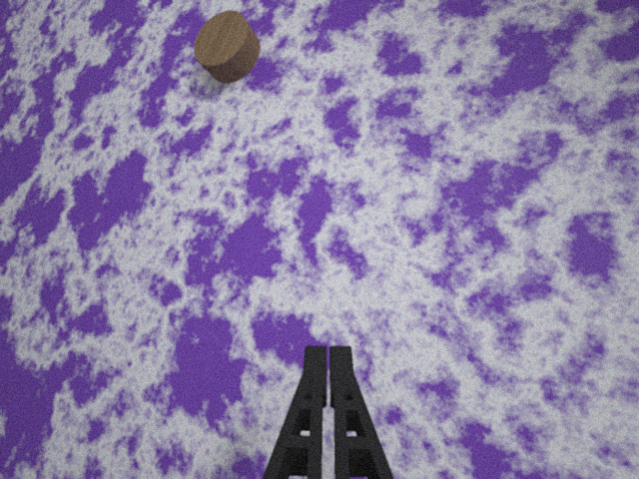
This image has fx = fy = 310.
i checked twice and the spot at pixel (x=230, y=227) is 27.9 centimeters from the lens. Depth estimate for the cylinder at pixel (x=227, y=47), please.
29 centimeters
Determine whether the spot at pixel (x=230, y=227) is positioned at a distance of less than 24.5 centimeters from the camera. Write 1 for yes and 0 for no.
0
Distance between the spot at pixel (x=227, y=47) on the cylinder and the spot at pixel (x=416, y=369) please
31.4 centimeters
